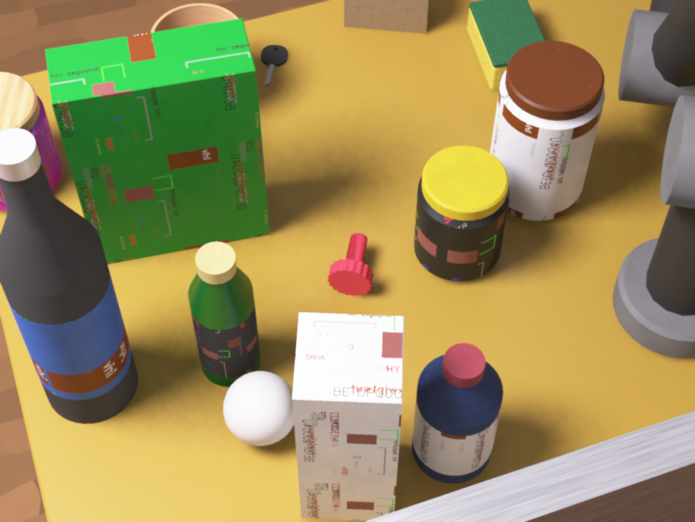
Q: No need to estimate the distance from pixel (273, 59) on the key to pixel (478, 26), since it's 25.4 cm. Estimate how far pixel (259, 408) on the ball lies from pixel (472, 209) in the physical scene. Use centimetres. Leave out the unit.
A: 29.1
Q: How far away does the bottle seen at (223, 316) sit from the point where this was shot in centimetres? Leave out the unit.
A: 114.2
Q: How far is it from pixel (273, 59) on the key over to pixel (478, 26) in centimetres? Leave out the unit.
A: 25.4
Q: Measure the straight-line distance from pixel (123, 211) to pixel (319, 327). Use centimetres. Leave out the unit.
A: 34.8
